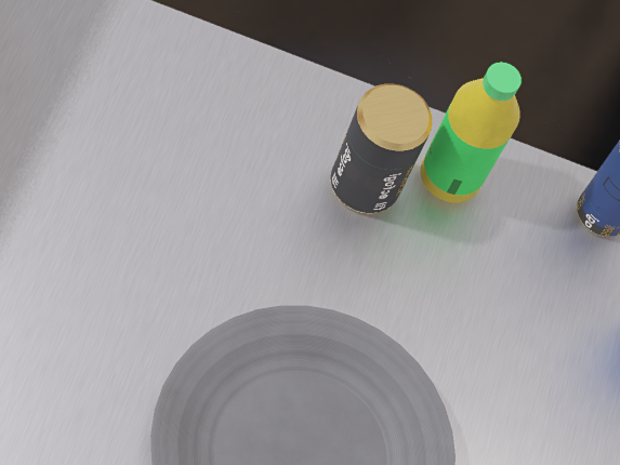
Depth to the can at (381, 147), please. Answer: Around 4.3 feet
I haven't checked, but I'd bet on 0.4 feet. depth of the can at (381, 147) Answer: Around 4.3 feet
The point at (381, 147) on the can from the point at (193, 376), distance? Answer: Around 0.8 feet
